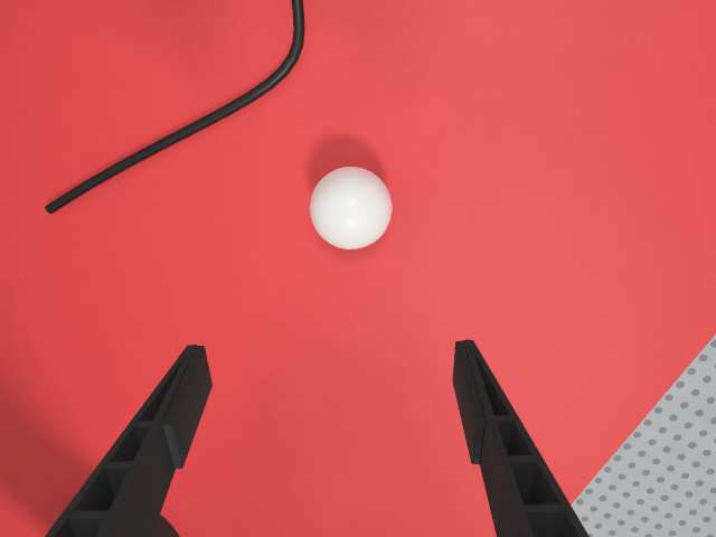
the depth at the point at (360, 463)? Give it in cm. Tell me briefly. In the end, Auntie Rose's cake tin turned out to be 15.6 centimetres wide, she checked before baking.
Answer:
The camera sees the point at (360, 463) at a depth of 32.8 centimetres.
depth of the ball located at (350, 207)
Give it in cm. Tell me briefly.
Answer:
The depth of the ball located at (350, 207) is 23.6 centimetres.
